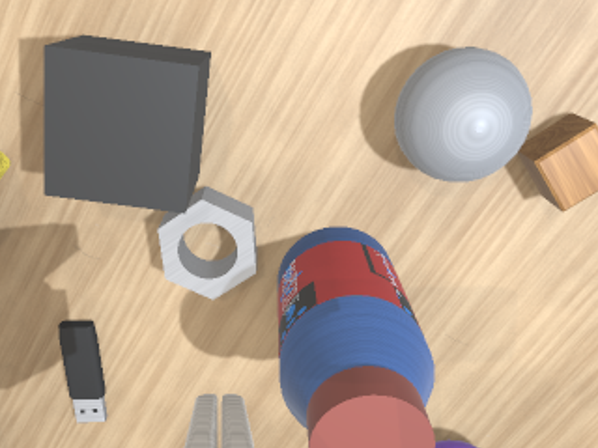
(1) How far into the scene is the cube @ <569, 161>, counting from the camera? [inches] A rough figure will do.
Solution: 9 inches
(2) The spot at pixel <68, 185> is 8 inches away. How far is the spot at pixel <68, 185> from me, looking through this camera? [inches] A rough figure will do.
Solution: 8 inches
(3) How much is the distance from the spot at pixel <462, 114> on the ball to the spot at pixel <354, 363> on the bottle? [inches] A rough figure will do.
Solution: 3 inches
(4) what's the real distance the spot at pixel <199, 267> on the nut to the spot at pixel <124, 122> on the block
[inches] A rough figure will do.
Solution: 3 inches
